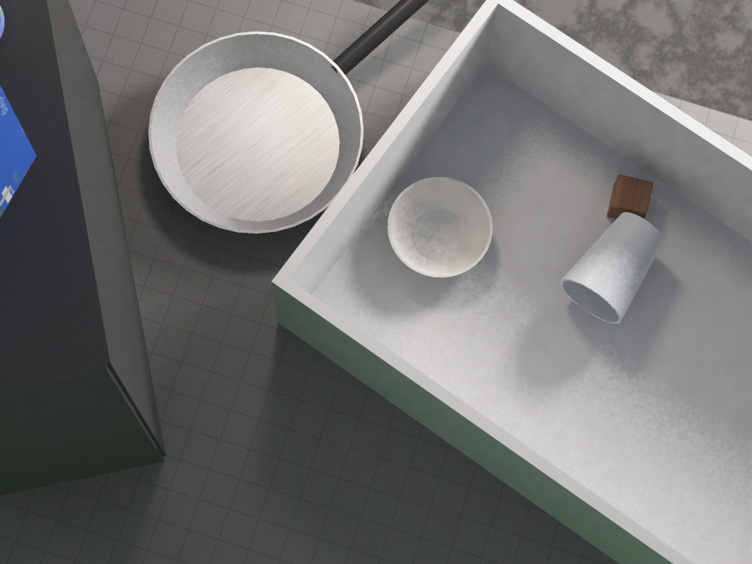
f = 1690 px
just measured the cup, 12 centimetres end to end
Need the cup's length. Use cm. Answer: 12
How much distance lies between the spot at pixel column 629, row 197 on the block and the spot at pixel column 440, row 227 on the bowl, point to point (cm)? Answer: 21
